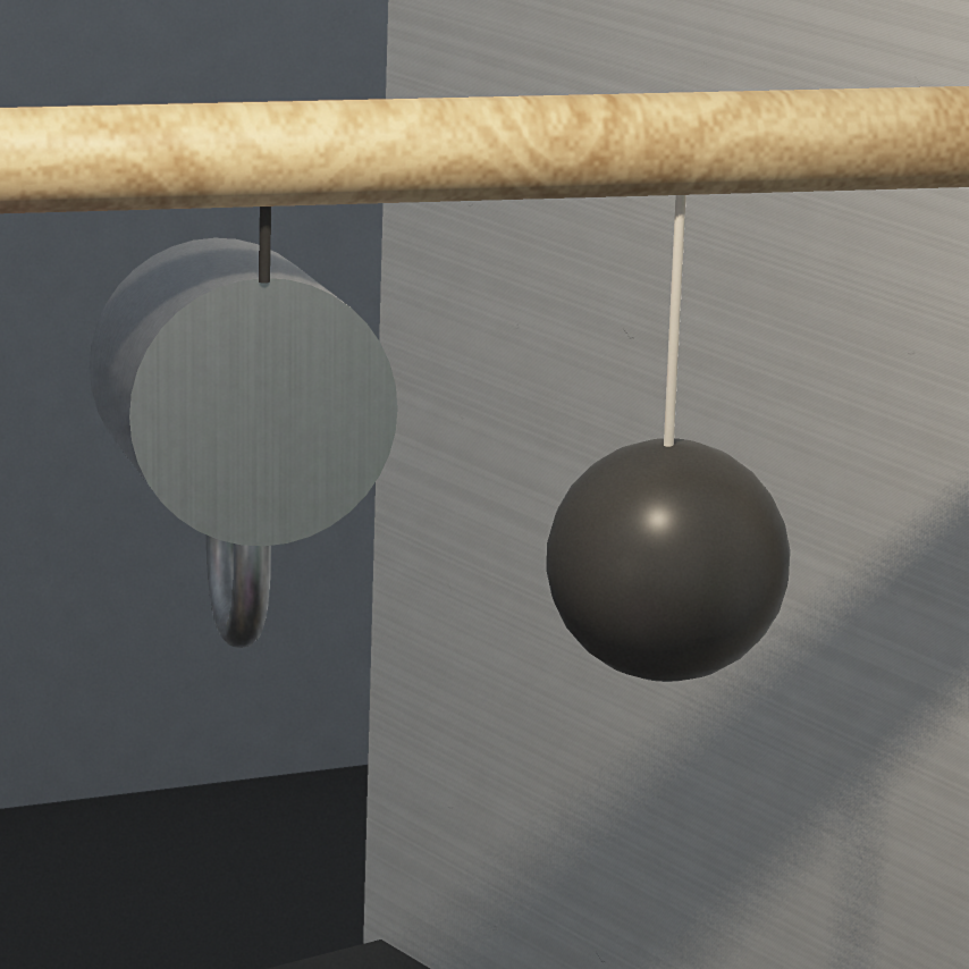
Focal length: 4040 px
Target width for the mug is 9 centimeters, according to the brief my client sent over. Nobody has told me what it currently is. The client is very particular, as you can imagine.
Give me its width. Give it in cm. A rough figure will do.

Roughly 7 centimeters

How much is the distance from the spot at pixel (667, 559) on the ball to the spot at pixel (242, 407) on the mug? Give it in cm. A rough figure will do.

Roughly 12 centimeters

